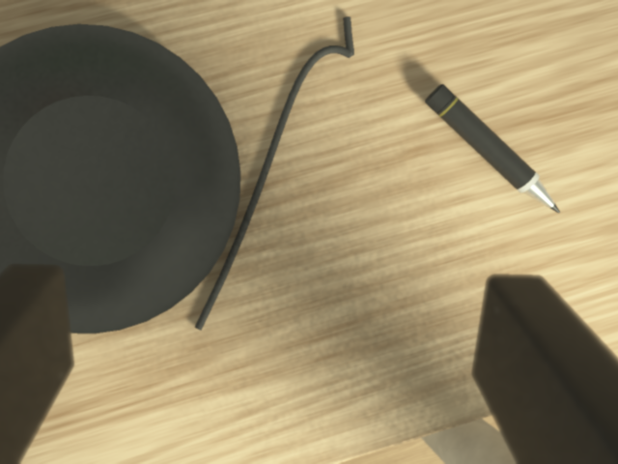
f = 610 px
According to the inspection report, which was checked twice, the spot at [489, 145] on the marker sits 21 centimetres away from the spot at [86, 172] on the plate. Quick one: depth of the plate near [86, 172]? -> About 31 centimetres.
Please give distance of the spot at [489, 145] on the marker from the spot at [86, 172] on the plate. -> 21 centimetres.
